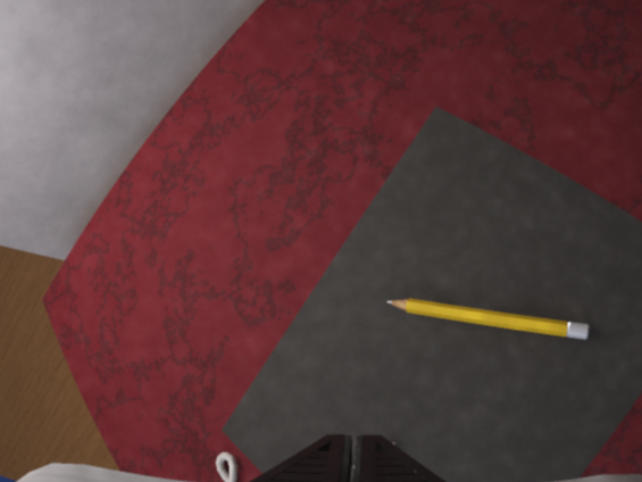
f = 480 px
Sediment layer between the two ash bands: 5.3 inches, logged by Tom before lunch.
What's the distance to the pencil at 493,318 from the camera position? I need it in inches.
12.1
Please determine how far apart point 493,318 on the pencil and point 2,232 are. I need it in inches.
25.3
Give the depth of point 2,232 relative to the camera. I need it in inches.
23.2
